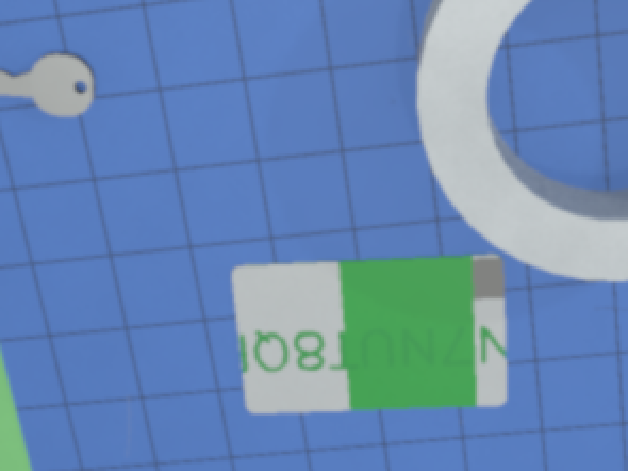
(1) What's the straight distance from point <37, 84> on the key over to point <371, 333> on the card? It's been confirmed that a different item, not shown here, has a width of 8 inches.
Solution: about 5 inches
